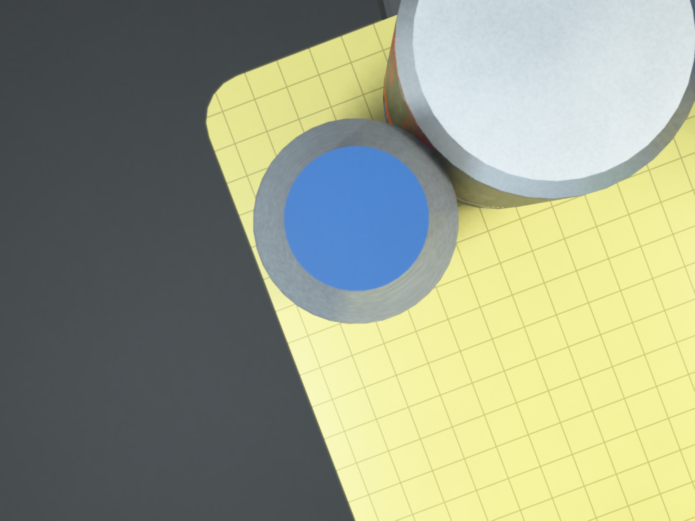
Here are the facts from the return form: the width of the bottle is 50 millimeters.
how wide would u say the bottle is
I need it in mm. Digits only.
50
